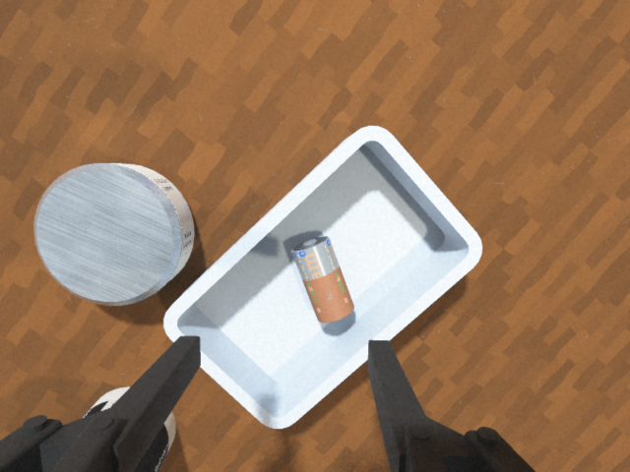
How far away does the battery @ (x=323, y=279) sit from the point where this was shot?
~236mm
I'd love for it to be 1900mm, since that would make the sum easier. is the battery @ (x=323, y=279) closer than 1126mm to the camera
yep
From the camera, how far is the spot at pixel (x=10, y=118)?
~241mm
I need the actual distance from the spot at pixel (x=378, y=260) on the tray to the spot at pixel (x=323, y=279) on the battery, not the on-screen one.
~47mm
